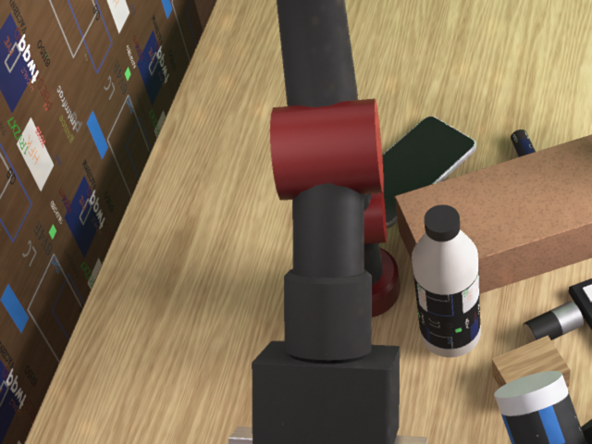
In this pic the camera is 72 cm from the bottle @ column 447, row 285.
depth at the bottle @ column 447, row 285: 72 cm
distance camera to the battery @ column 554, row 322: 77 cm
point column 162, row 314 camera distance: 85 cm
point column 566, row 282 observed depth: 81 cm
